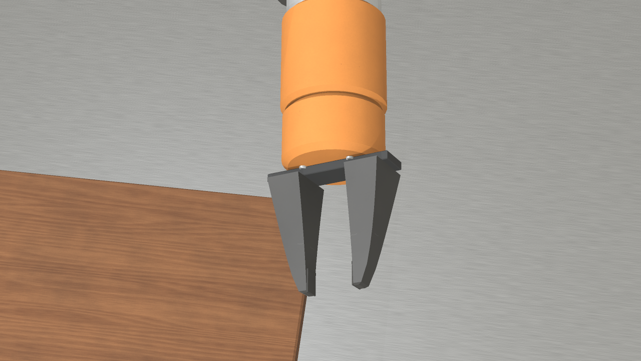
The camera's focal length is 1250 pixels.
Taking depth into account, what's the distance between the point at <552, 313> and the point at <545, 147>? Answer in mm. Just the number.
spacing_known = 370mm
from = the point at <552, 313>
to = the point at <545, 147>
370

